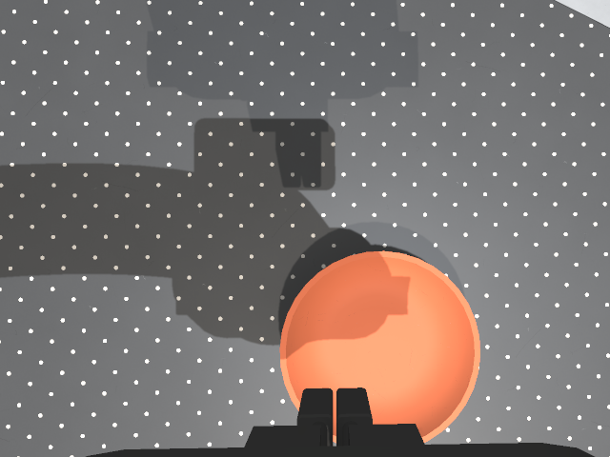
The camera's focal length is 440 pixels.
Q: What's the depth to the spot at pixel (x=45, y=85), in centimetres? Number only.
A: 26
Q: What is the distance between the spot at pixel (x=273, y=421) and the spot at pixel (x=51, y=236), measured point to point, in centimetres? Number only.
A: 15.9
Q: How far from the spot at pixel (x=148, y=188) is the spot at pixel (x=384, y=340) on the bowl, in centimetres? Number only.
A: 15.5
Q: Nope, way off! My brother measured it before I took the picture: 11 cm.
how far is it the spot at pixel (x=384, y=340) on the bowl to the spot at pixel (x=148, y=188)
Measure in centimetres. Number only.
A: 11
